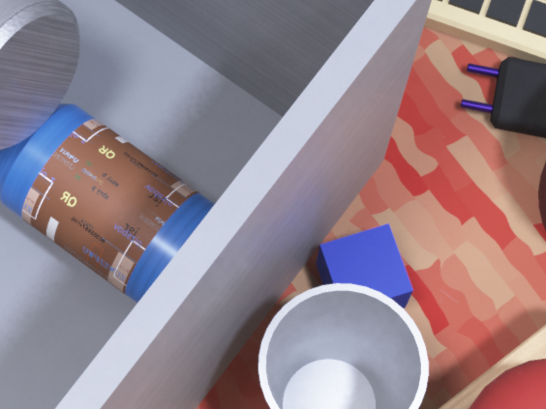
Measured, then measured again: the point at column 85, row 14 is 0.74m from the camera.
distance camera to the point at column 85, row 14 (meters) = 0.74
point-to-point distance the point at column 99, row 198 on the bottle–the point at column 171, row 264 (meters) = 0.159
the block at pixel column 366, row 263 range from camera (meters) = 0.684
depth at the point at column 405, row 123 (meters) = 0.733
